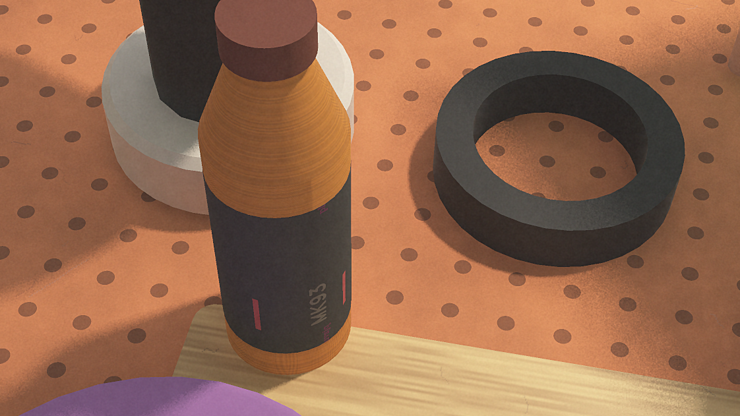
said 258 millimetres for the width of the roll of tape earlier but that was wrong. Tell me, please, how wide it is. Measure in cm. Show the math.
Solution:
Depth ~ 49.7 cm
Opposite edges: (434, 145), (681, 172)
Size in the image = sqrt((681 - 434)**2 + (172 - 145)**2) = 248 px
Focal length ~ 1170 px
Real size = depth * size in the image / focal length = 49.7 * 248 / 1170 = 10.5 cm
